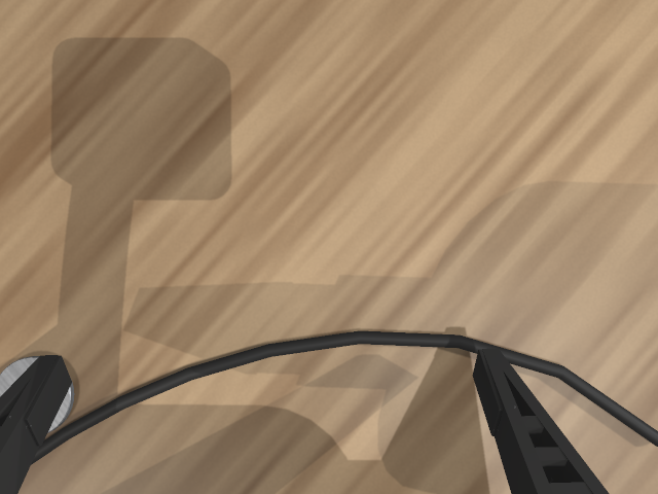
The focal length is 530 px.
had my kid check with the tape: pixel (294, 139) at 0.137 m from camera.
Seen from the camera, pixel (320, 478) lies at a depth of 0.131 m.
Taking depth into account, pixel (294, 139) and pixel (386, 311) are 0.05 m apart.
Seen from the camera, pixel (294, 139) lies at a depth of 0.137 m.
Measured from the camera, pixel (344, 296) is 0.134 m away.
